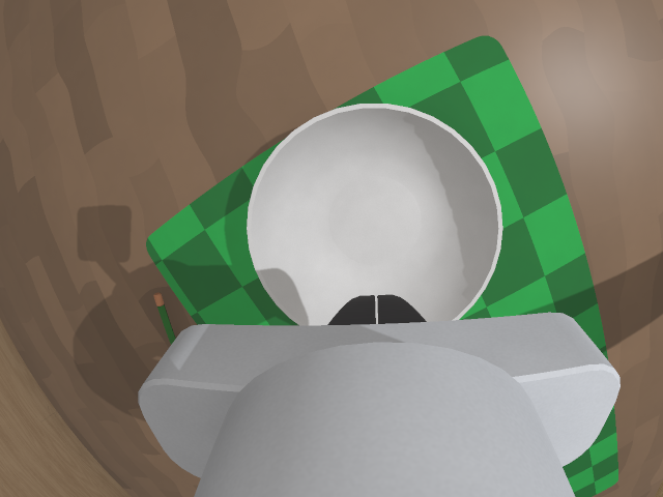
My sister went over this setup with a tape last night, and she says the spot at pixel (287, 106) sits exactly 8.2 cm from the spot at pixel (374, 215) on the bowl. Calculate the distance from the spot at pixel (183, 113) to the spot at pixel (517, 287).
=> 24.3 cm
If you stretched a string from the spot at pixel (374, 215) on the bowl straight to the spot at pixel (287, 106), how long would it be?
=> 8.2 cm
